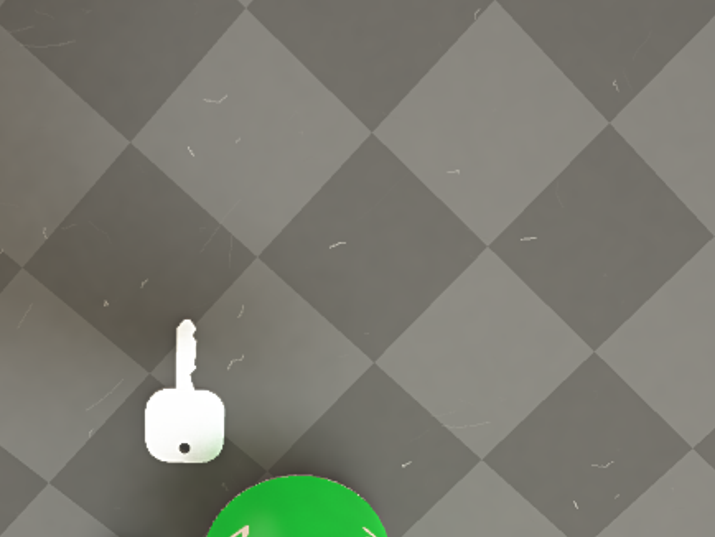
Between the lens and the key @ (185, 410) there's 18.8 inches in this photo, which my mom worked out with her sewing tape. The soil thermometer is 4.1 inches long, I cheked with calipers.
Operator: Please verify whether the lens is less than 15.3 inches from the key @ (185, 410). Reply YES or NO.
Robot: NO
